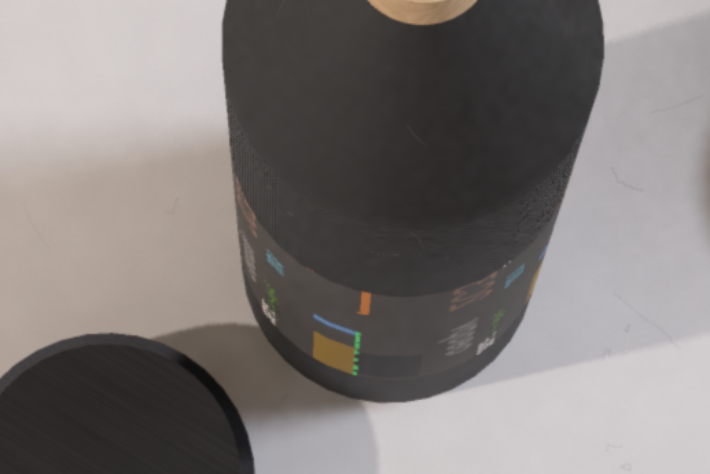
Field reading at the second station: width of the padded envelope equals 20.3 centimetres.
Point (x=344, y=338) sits 87.2 centimetres from the camera.
